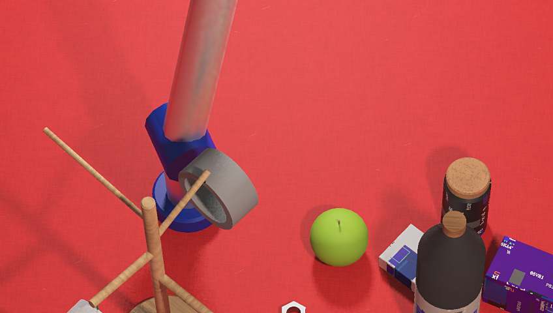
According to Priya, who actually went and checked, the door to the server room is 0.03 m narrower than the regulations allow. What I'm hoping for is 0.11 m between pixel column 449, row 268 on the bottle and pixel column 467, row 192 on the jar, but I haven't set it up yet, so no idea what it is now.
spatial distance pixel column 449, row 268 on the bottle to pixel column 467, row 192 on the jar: 0.22 m.
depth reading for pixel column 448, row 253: 2.81 m.
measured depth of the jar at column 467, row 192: 3.02 m.
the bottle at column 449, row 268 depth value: 2.82 m.
